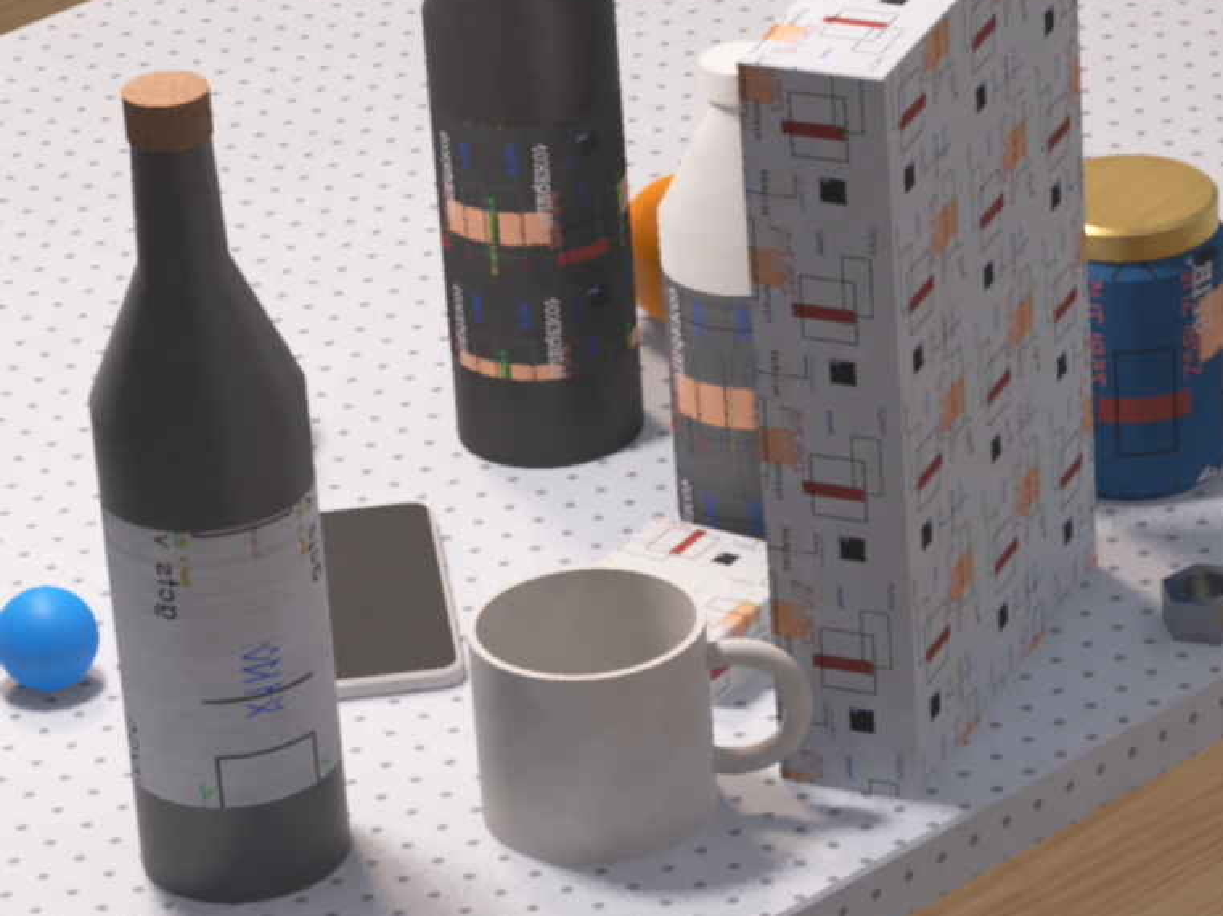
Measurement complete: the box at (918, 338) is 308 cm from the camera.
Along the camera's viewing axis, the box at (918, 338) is 308 cm out.
